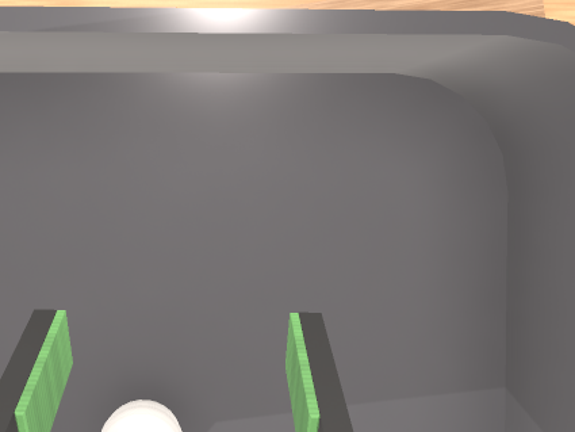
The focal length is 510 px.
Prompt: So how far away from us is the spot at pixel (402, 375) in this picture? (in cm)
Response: 22

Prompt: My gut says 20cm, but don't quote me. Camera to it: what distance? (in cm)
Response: 22

